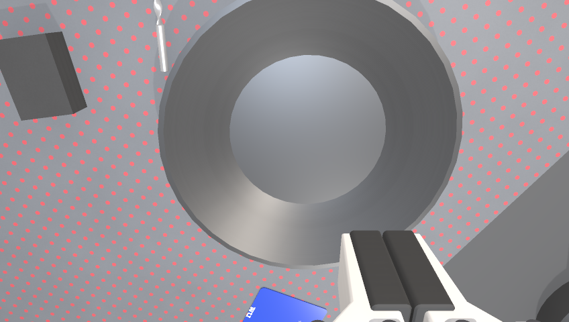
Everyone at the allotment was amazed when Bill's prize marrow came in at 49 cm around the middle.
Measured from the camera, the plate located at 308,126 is 22 cm away.
